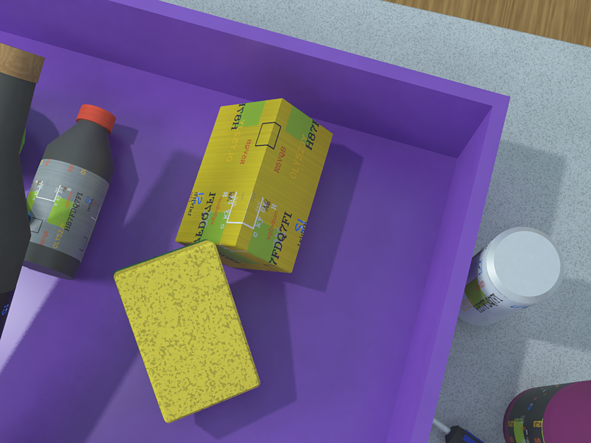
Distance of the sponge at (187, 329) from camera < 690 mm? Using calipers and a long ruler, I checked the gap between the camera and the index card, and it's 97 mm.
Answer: Yep.
